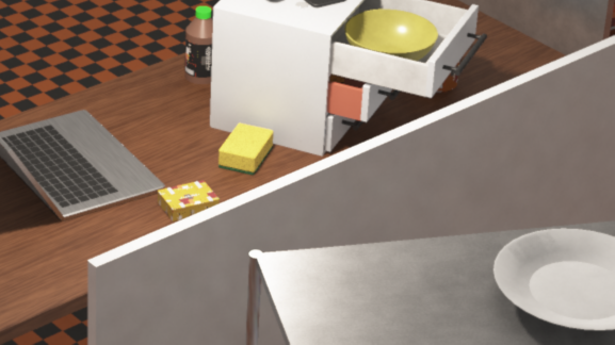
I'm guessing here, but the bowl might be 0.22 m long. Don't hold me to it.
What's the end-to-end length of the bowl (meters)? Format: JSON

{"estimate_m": 0.17}

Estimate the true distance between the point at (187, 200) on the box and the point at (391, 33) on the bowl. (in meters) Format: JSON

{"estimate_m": 0.53}

